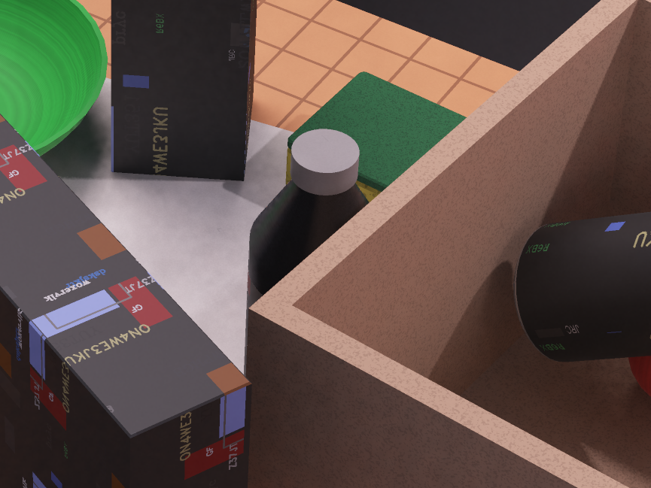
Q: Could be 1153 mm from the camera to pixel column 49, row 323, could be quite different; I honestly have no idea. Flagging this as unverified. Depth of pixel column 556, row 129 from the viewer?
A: It's 1406 mm away.
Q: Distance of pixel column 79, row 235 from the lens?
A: About 1218 mm from the camera.
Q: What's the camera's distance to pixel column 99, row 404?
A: Maybe 1149 mm.
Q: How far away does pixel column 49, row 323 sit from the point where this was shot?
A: It's about 1179 mm away.
